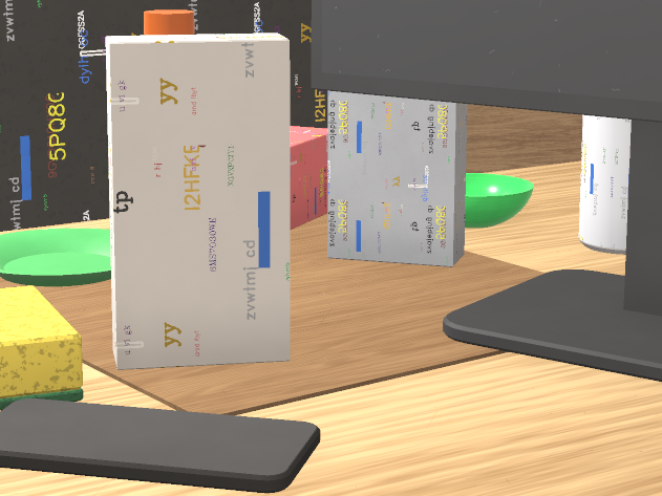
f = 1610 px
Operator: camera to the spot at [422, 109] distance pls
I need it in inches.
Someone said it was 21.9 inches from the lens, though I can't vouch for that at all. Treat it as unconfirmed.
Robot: Close to 43.2 inches.
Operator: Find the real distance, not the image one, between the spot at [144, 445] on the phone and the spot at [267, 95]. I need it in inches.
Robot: Estimated: 8.4 inches.
